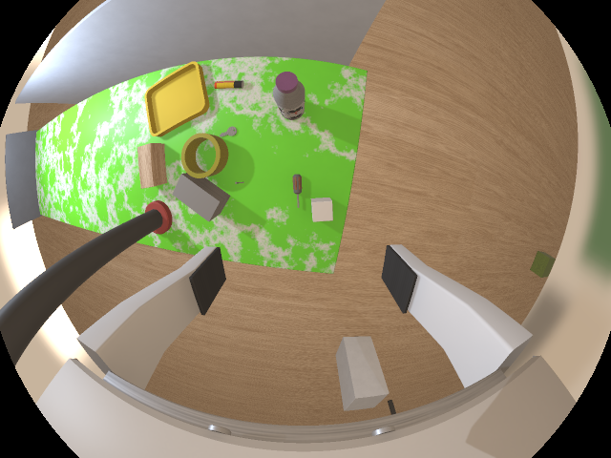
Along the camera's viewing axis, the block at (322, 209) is 40 cm out.
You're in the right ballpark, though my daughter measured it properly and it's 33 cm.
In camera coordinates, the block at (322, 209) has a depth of 33 cm.
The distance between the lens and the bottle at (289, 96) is 20 cm.
